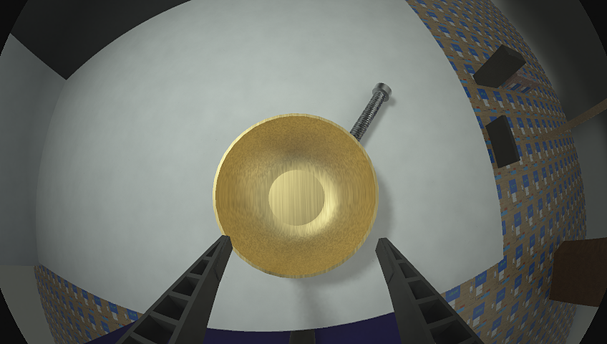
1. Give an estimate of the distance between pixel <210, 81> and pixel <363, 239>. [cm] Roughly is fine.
about 30cm
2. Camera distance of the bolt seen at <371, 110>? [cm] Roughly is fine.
about 23cm
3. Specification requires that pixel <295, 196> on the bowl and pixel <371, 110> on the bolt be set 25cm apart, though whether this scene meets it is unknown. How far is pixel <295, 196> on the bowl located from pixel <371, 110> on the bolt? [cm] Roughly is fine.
about 14cm
